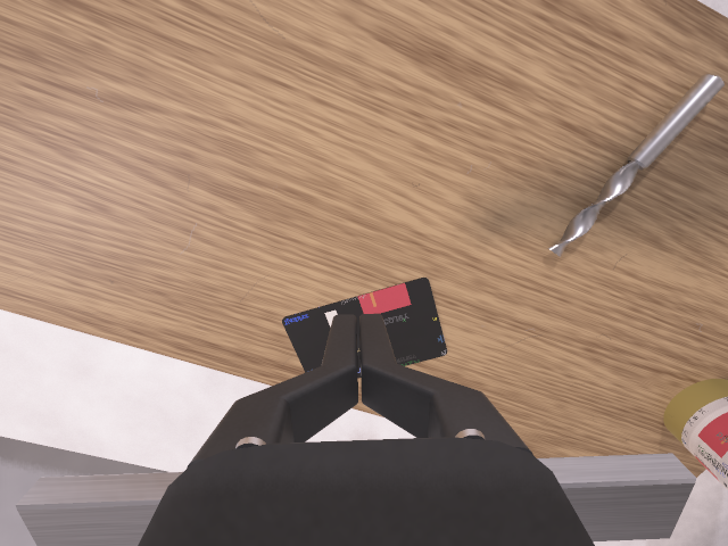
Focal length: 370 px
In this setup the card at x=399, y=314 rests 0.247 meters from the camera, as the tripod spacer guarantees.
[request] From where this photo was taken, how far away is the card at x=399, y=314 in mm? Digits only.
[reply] 247
